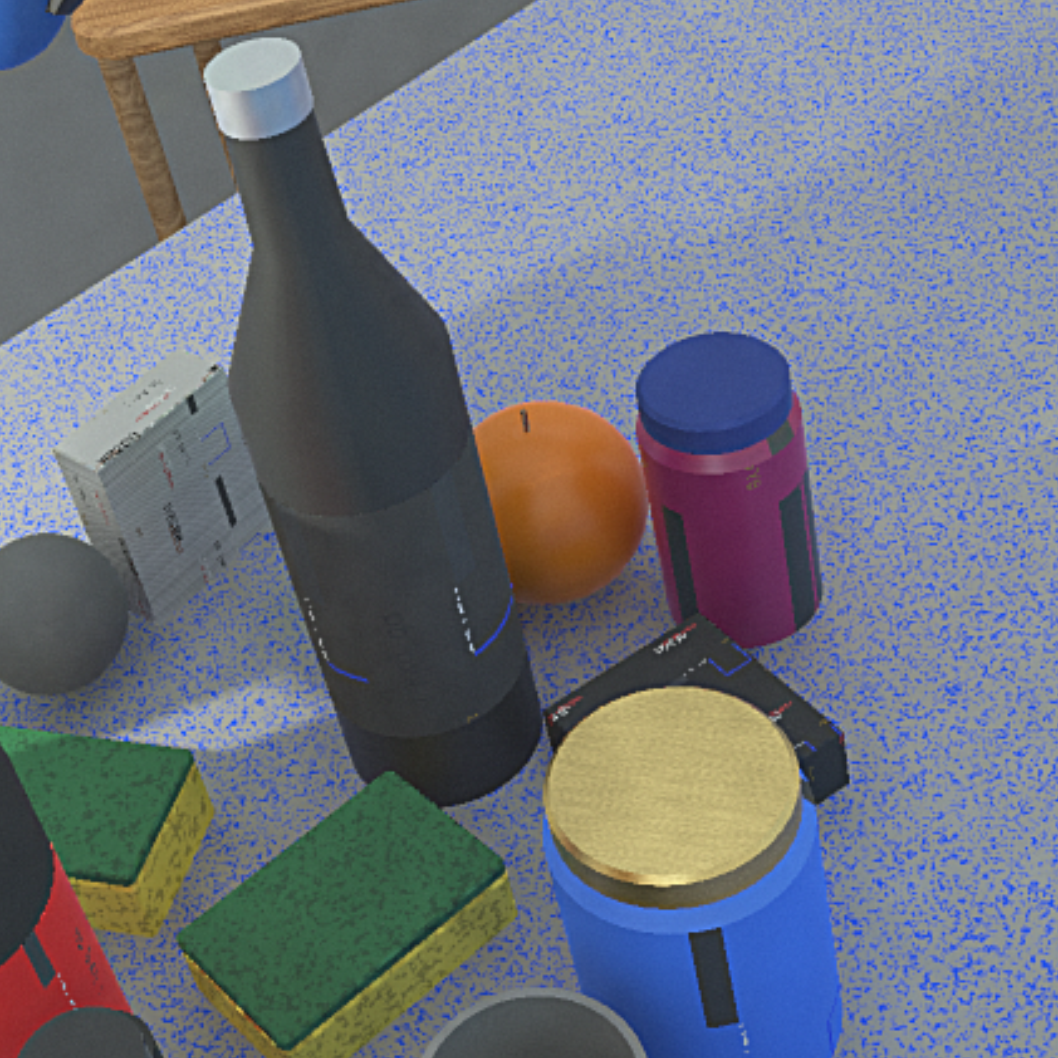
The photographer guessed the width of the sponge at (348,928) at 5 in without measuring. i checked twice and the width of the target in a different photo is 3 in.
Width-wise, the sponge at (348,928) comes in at 3 in.
